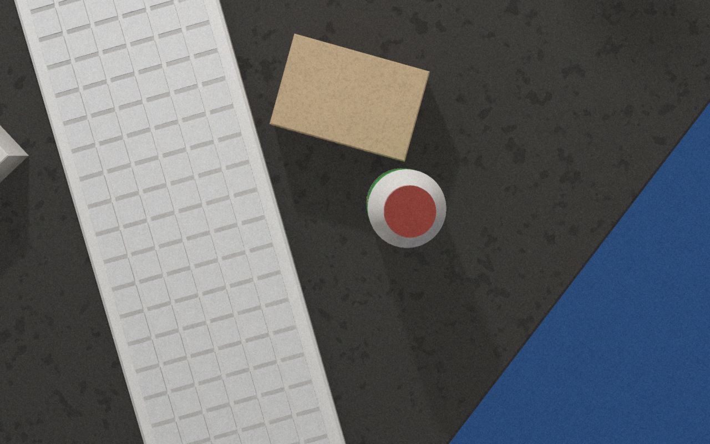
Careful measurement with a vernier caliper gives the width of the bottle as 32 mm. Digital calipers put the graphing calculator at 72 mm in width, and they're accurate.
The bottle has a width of 32 mm.
